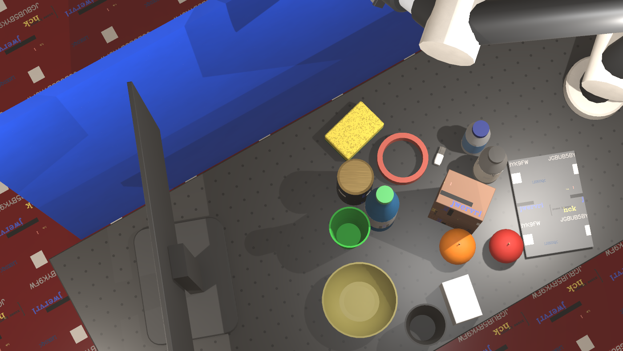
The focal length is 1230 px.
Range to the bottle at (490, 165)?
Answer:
7.2 ft.
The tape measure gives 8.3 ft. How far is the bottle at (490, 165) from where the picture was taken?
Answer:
8.3 ft.
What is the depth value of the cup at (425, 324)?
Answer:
8.6 ft.
